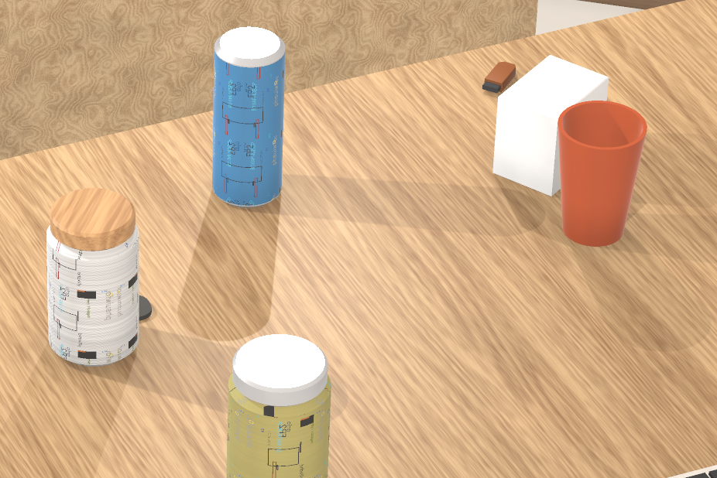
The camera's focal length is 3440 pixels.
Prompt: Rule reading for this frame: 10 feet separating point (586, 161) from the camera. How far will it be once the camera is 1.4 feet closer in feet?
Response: 8.6 feet

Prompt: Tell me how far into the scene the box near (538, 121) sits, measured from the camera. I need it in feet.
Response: about 10.3 feet

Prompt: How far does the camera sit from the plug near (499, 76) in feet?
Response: about 10.9 feet

